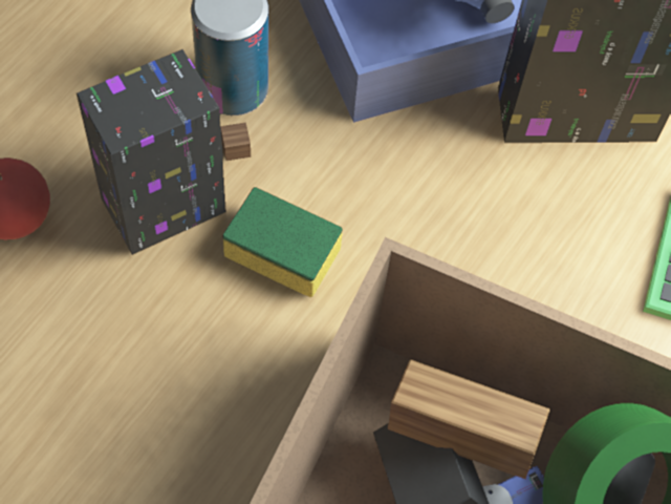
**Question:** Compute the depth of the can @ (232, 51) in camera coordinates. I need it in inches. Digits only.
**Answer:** 41.8

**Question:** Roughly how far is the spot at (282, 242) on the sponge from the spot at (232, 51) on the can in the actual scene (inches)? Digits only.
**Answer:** 6.6

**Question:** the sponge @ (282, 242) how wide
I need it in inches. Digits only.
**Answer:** 3.6

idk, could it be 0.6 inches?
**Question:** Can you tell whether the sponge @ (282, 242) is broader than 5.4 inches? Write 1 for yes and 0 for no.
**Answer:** 0

